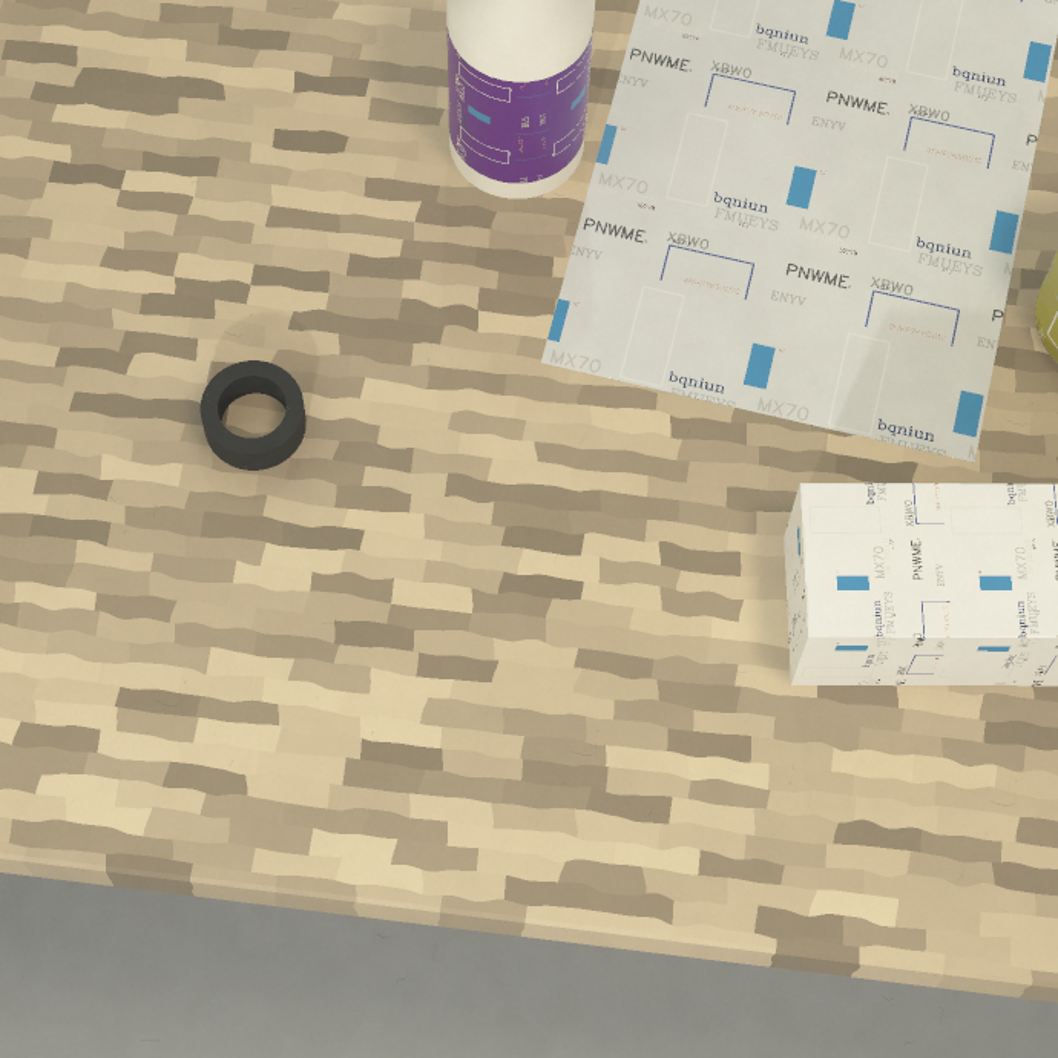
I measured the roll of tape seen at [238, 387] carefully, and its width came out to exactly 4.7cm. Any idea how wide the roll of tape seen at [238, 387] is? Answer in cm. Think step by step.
Physical size = 4.7 cm (from the question)
Answer: 4.7 cm
